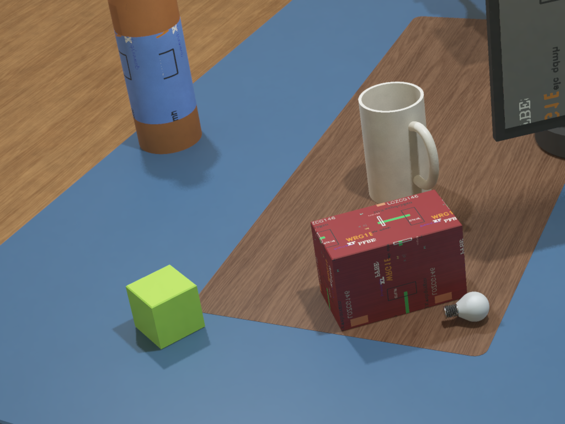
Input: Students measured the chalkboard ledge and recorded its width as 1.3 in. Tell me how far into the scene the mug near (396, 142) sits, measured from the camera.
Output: 51.3 in.
